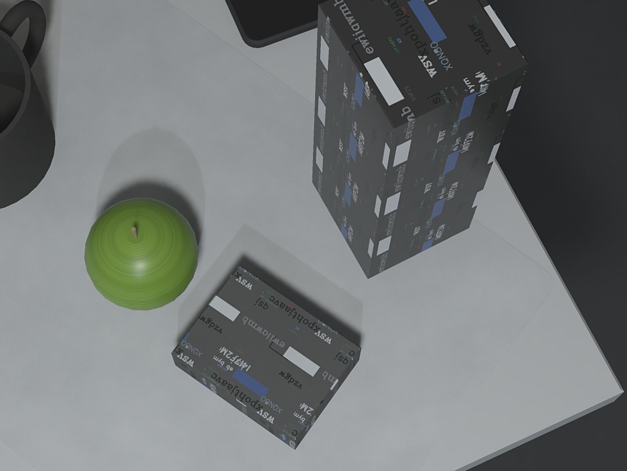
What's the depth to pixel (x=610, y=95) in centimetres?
159 cm

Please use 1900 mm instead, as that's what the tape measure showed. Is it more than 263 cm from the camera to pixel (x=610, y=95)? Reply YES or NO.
NO

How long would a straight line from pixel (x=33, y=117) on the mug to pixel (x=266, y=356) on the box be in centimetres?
22.7 cm

